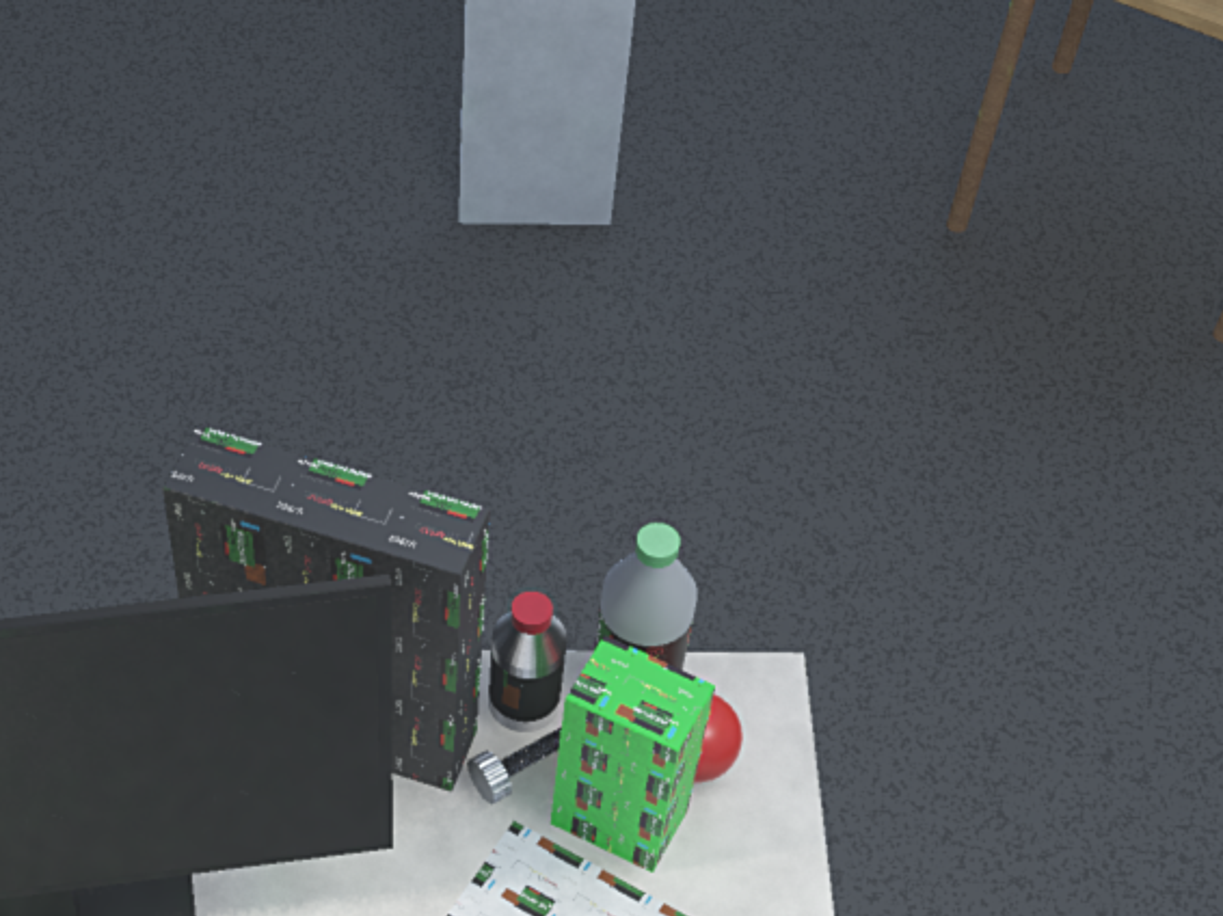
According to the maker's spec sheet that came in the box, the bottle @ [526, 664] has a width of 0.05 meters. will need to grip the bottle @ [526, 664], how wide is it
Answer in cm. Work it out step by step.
True size = 5.0 cm, as given
No estimate is needed, so the answer is 5.0 cm.
